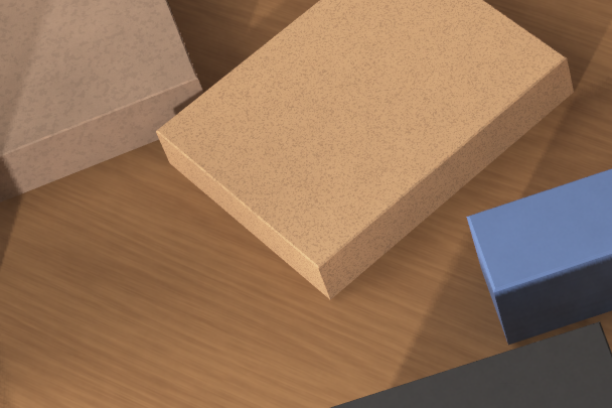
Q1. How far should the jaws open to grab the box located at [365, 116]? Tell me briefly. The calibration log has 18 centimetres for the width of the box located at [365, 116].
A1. The box located at [365, 116] measures 18 centimetres across.

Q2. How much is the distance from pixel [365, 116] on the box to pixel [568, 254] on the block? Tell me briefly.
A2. Straight-line distance, pixel [365, 116] on the box to pixel [568, 254] on the block: 15.8 centimetres.

